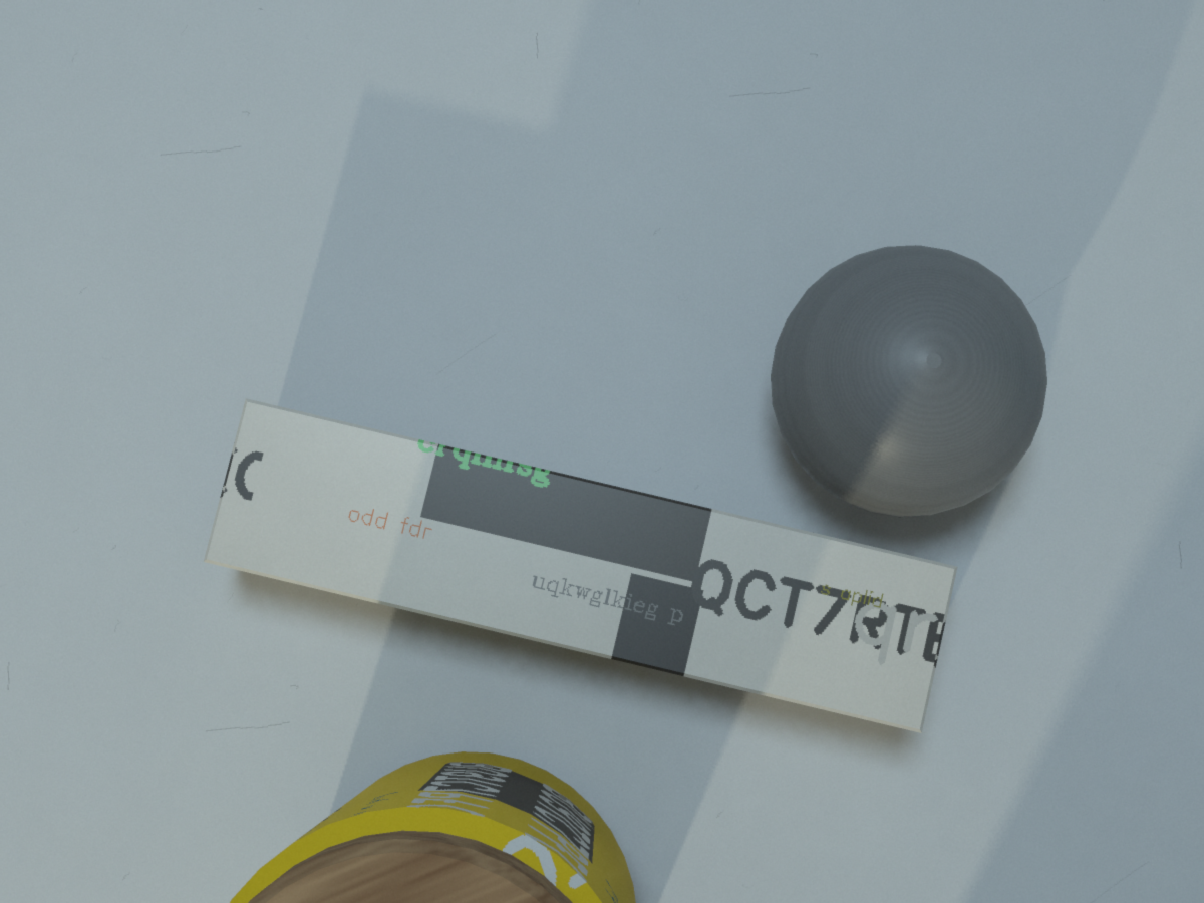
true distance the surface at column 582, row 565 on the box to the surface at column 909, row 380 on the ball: 9 cm
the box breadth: 4.1 cm
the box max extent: 17.8 cm
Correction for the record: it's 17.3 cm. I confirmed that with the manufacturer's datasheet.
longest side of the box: 17.3 cm
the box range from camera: 38.5 cm
